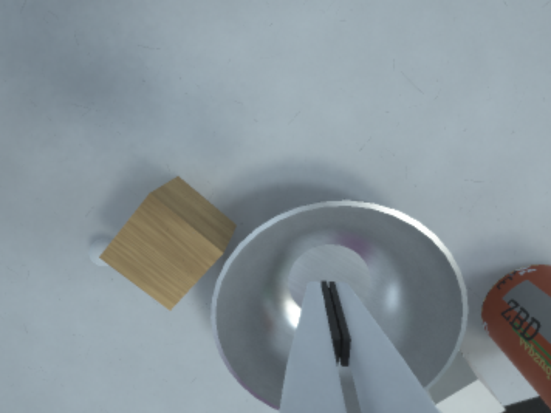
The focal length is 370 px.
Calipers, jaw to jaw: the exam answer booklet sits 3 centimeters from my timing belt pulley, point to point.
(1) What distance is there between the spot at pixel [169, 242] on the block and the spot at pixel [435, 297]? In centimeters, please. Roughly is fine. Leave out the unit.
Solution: 18
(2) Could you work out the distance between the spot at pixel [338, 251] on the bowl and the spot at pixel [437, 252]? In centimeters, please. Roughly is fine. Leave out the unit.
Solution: 7
